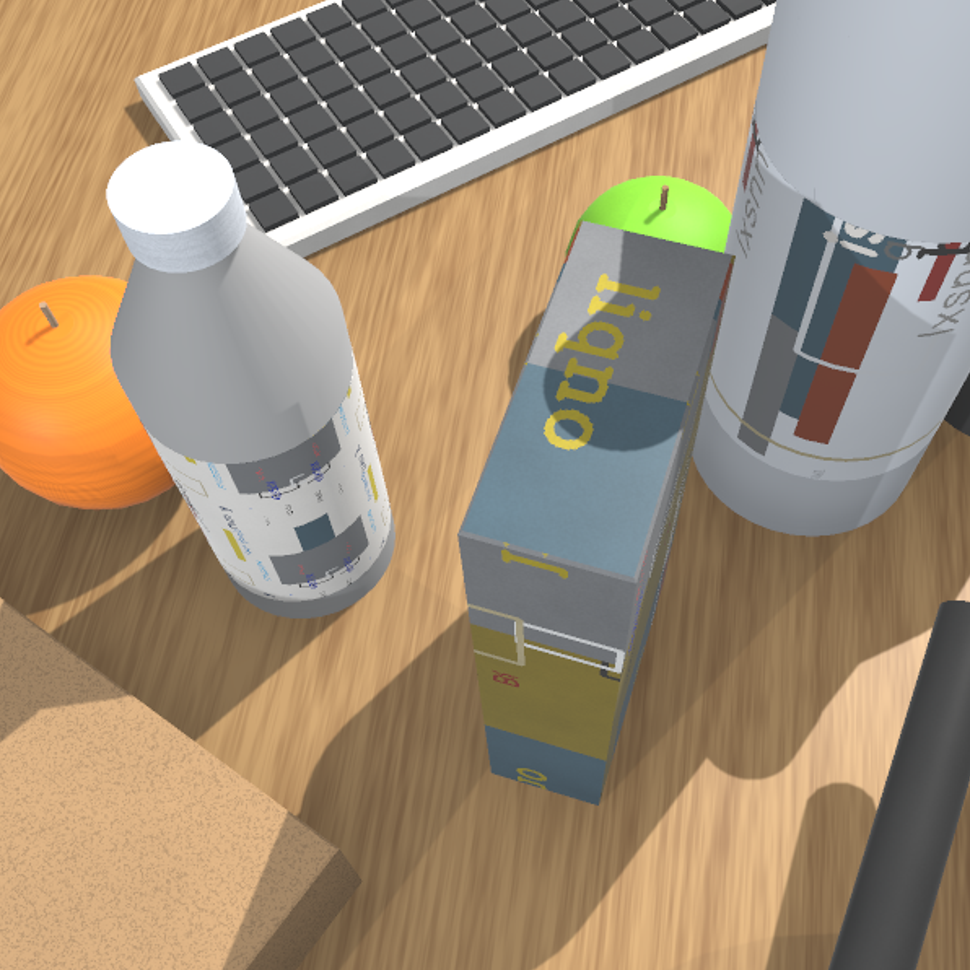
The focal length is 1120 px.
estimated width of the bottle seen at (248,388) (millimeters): 63
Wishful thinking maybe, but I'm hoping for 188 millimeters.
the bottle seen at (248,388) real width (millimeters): 63
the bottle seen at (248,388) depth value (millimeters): 294
